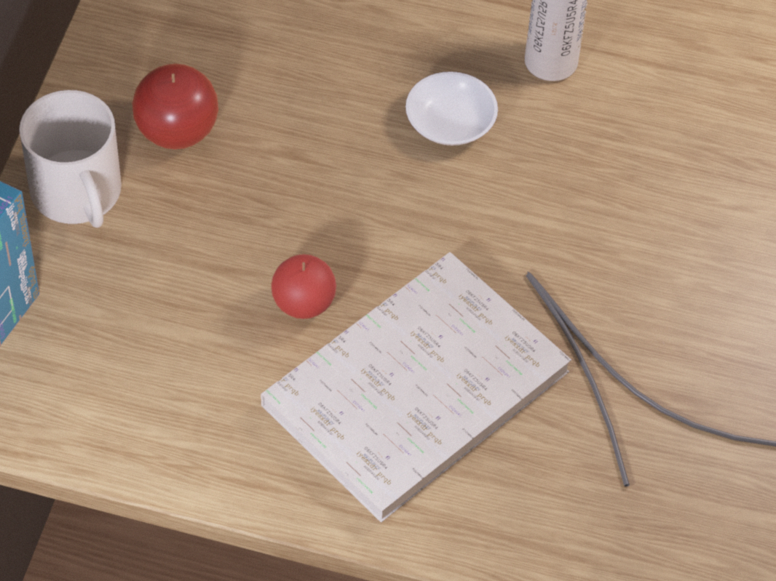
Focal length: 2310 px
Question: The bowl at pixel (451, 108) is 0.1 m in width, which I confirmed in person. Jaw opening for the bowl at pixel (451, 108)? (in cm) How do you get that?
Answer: Physical span ≈ 10.0 cm (your figure)
Answer: 10.0 cm
